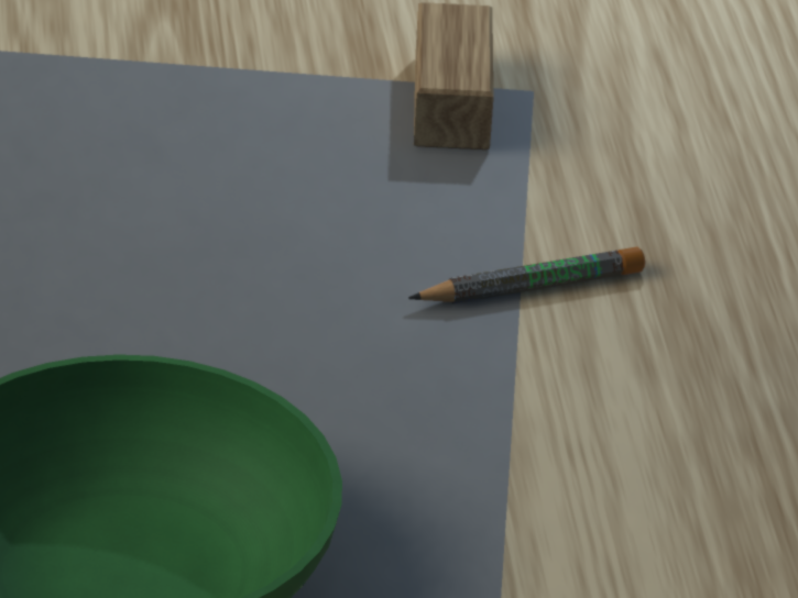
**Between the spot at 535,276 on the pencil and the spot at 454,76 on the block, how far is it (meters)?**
Around 0.11 m

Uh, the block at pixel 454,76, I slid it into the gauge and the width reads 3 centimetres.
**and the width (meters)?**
0.03 m

